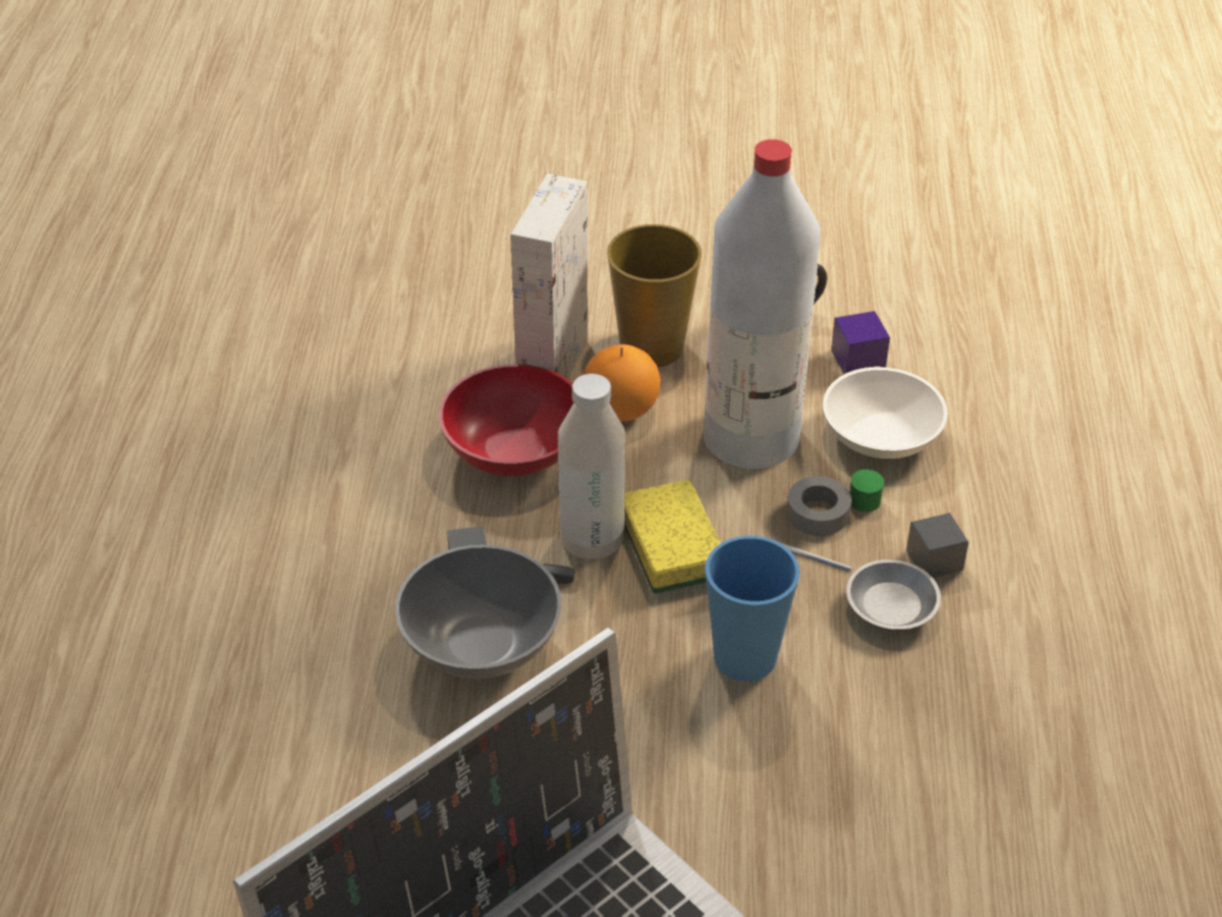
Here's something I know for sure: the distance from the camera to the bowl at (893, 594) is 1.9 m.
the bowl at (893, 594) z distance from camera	1.9 m.
